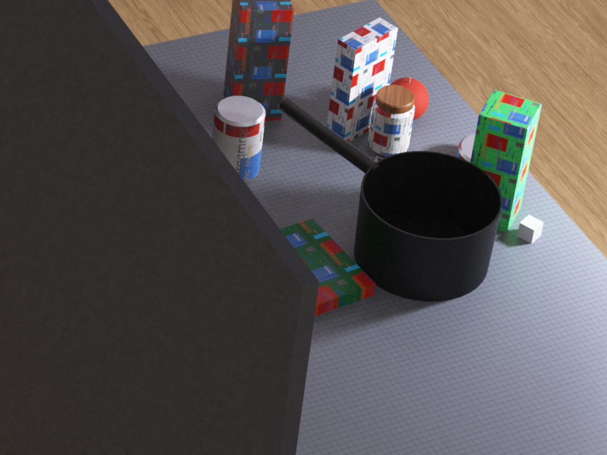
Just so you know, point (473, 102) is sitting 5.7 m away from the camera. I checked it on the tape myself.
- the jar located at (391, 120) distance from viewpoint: 3.93 m
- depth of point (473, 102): 5.7 m
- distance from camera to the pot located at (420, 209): 3.86 m
